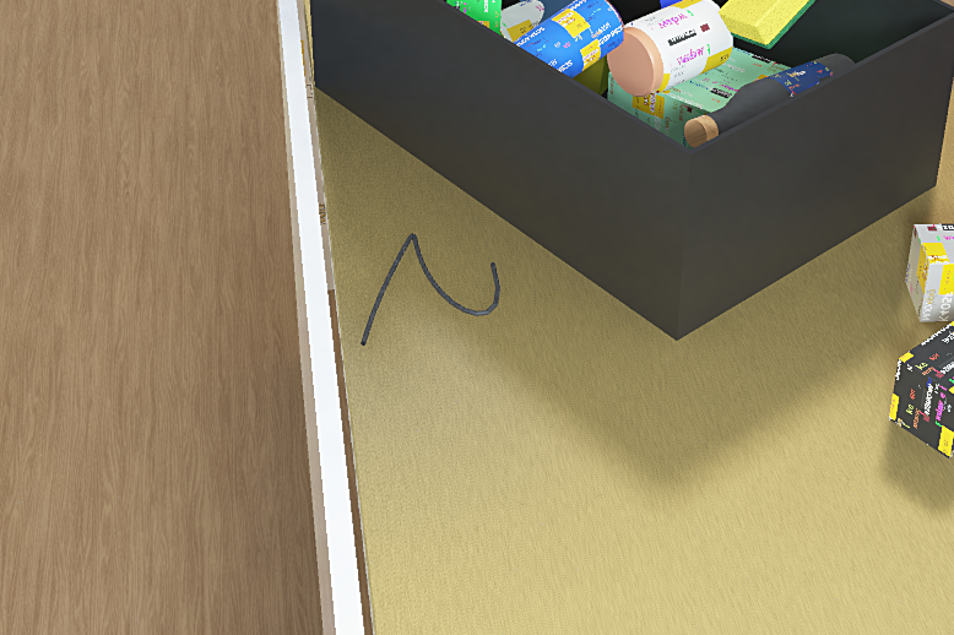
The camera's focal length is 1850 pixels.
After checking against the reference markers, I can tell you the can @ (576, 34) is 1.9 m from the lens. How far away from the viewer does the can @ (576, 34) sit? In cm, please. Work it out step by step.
Distance = 190.0 cm (given)
There's nothing to calculate: the depth is 190.0 cm.
